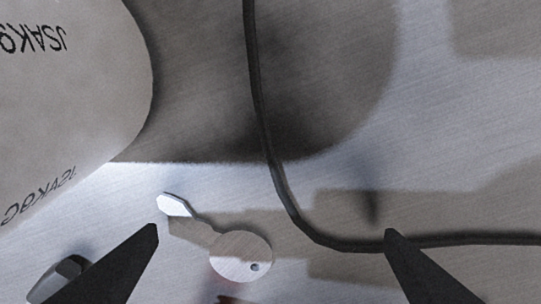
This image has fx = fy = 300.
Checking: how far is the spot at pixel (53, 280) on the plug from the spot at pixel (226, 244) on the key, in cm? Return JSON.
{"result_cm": 6.7}
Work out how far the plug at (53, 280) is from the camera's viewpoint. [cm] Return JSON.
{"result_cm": 11.6}
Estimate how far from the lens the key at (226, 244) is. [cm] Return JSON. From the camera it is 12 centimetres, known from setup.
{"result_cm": 12}
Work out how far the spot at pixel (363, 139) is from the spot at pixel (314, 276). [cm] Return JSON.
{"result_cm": 6.2}
